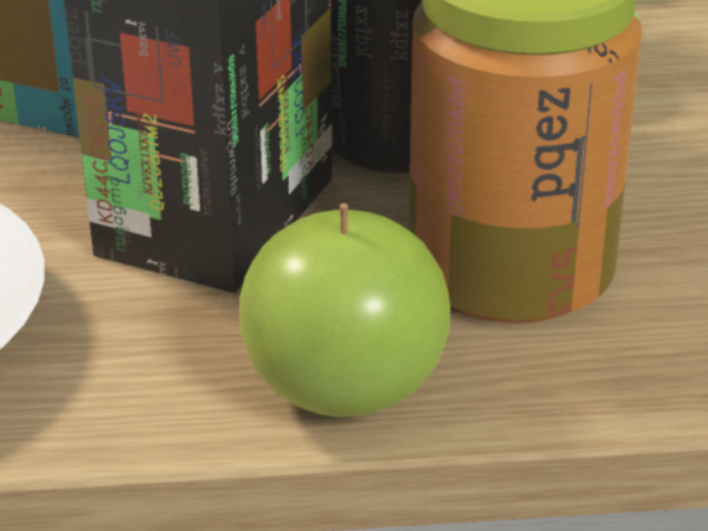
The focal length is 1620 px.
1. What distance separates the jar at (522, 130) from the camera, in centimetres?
About 53.4 cm.
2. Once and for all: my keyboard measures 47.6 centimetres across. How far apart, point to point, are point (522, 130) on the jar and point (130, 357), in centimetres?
I'd say 15.9 cm.
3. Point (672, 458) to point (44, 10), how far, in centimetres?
About 31.5 cm apart.
